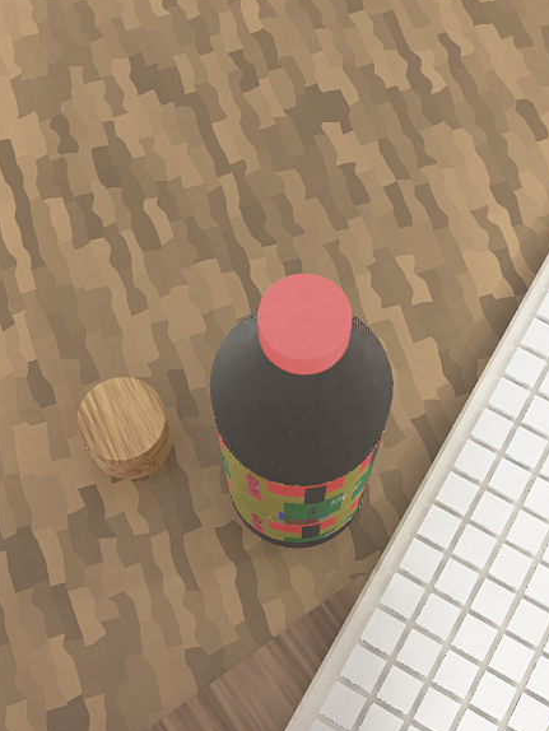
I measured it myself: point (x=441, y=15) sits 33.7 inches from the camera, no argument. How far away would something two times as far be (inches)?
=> 67.4
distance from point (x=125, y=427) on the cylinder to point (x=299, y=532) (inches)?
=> 5.3
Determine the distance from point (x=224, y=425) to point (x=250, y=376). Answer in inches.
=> 1.6
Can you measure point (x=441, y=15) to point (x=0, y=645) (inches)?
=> 23.5
